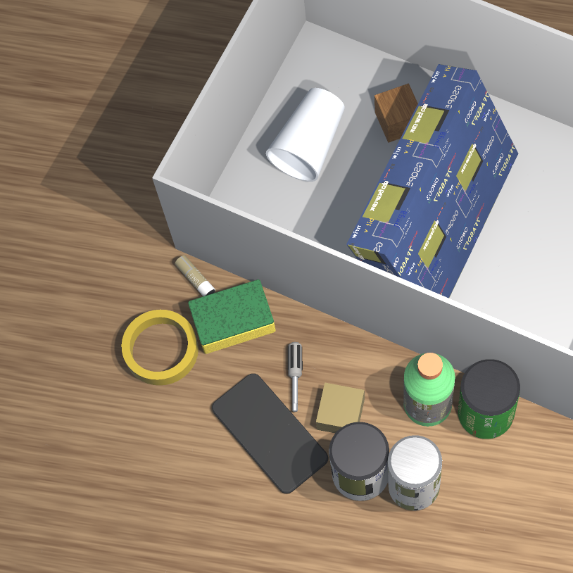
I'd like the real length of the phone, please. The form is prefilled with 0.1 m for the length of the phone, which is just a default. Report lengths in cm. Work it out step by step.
Depth ≈ 203.2 cm
Endpoints: (232, 388), (308, 477)
Span in pixels = √((308 − 232)² + (477 − 388)²) = 117 px
Focal length ≈ 1570 px
True span = depth × span in pixels / focal length = 203.2 × 117 / 1570 = 15.1 cm
